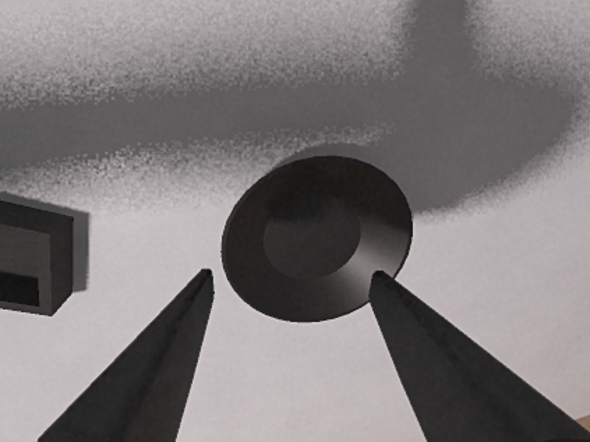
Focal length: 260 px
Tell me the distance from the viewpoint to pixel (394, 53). 0.17 m
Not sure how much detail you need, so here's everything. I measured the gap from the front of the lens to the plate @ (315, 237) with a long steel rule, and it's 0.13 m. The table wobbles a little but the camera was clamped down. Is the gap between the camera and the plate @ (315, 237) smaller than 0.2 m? yes
